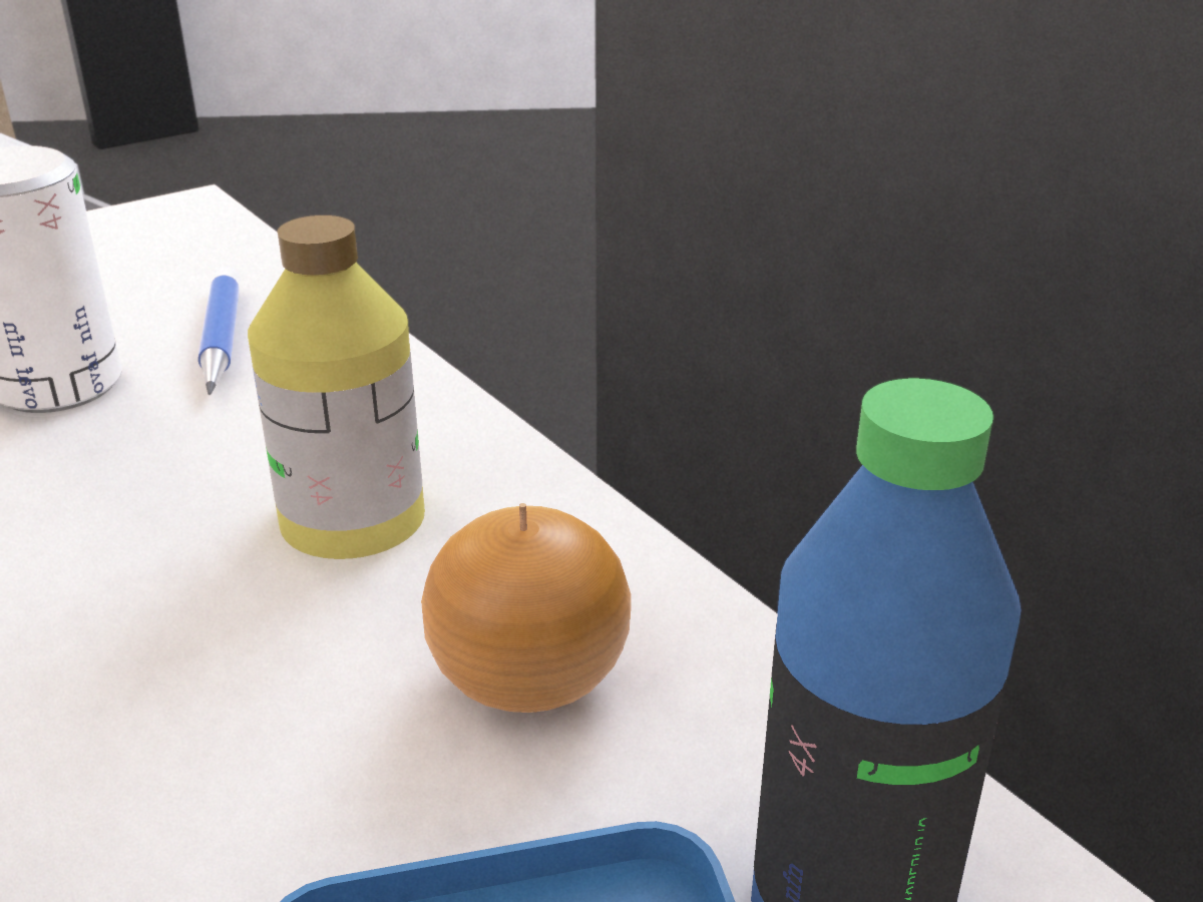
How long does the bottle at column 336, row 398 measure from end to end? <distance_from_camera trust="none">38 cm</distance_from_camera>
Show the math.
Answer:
Distance from the camera ≈ 51.9 cm
Endpoints: (311, 217), (360, 556)
Span in the image = √((360 - 311)² + (556 - 217)²) = 343 px
Focal length ≈ 1250 px
True span = distance from the camera × span in the image / focal length = 51.9 × 343 / 1250 = 14.2 cm
